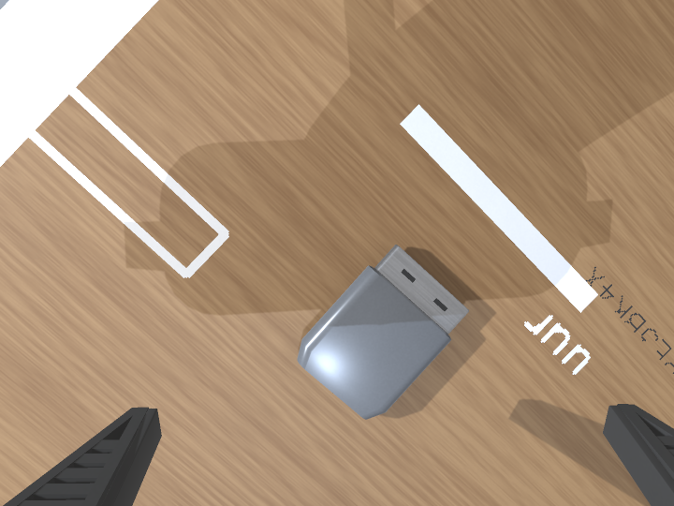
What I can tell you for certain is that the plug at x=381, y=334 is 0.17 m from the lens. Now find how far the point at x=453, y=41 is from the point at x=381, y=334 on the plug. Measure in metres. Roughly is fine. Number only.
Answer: 0.1
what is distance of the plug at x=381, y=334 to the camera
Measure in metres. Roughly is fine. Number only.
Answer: 0.17
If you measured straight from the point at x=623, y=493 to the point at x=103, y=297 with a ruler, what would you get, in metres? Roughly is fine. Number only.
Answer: 0.19
